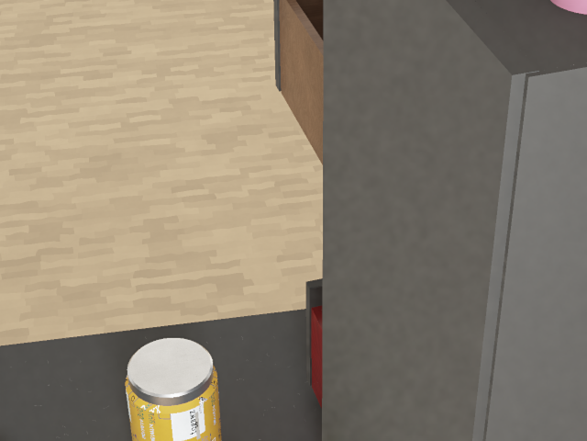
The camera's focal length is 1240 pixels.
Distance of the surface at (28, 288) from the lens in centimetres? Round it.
250

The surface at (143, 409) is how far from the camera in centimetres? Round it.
116

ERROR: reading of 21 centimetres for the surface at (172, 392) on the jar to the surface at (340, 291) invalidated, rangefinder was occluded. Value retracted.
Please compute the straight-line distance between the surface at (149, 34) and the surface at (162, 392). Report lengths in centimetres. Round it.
231

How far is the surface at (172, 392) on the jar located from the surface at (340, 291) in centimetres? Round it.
22

